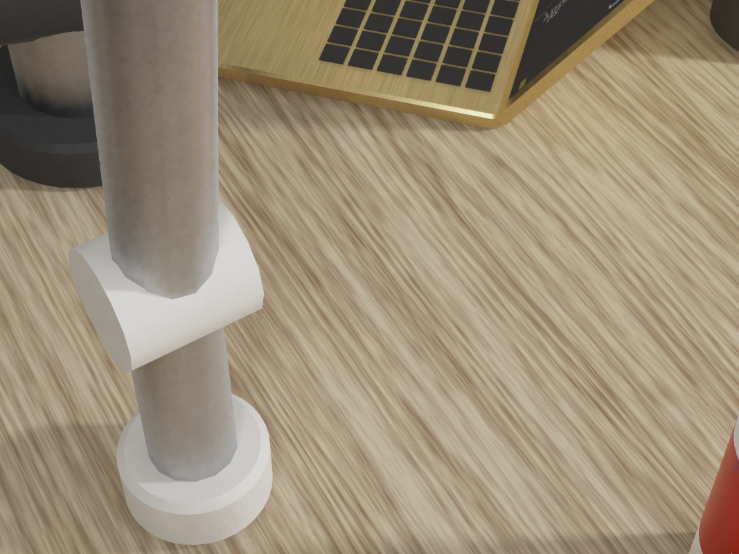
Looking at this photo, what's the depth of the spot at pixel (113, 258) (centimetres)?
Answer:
52.4 centimetres
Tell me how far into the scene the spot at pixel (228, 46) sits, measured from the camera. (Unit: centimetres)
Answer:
87.2 centimetres
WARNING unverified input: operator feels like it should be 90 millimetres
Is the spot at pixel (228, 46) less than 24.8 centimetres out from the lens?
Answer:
No
